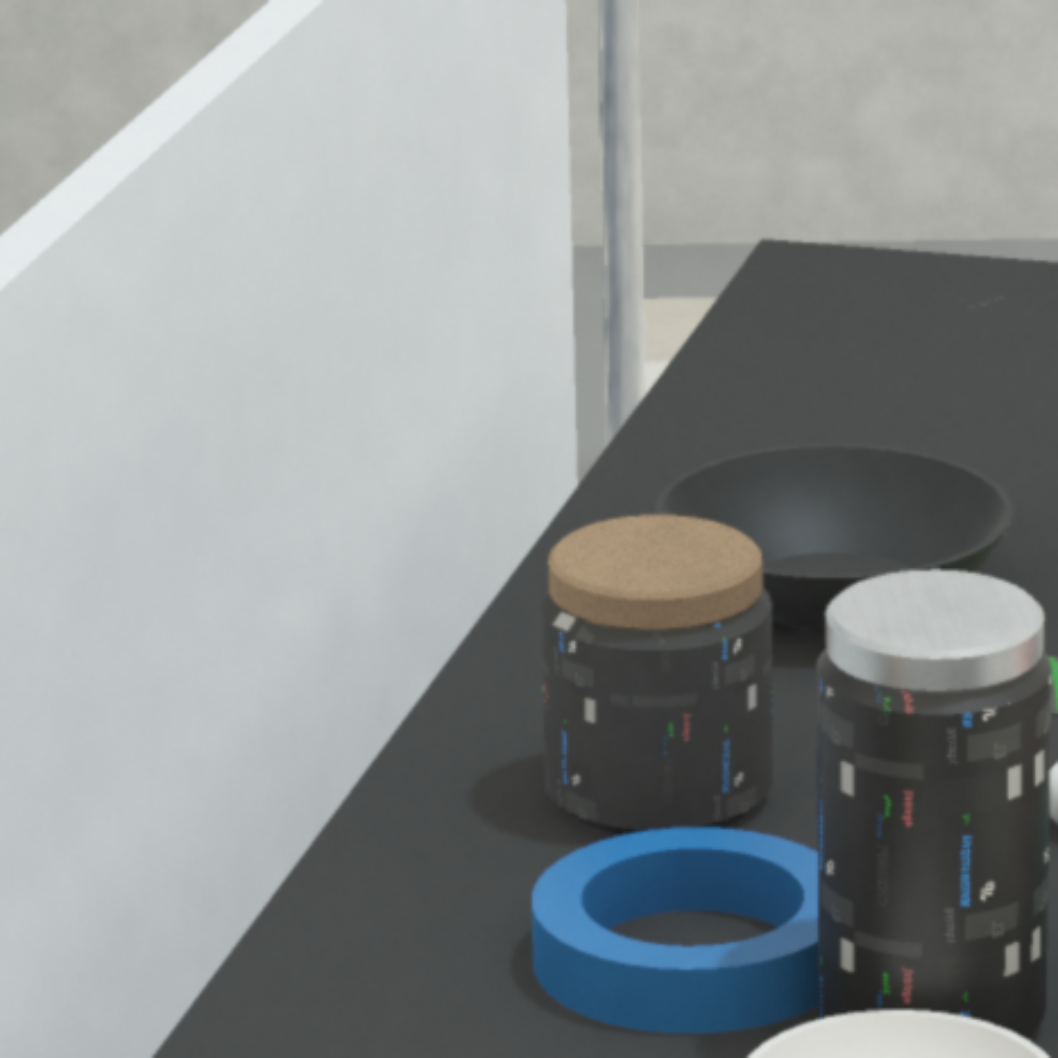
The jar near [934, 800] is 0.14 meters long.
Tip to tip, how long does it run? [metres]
0.14 meters.

